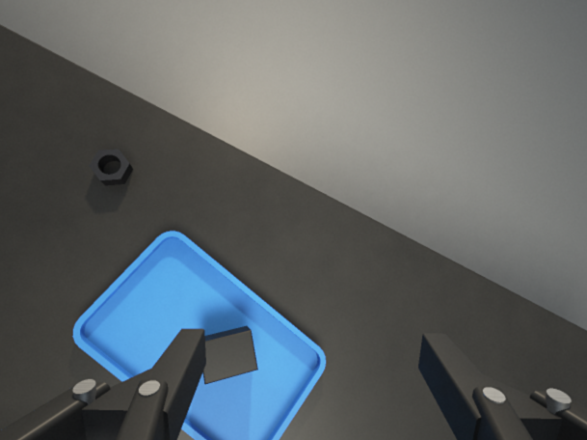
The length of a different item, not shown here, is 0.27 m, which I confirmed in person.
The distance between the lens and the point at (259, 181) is 0.302 m.
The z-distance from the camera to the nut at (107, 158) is 0.269 m.
